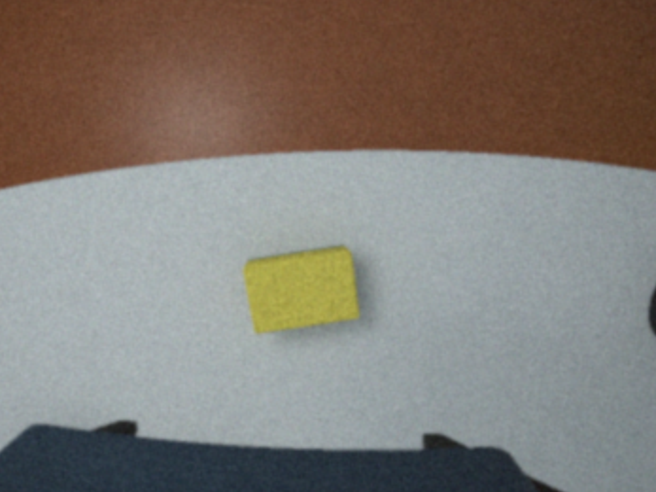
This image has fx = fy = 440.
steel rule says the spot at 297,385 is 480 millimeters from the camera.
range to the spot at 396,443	499 millimeters.
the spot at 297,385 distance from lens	480 millimeters.
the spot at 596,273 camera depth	493 millimeters.
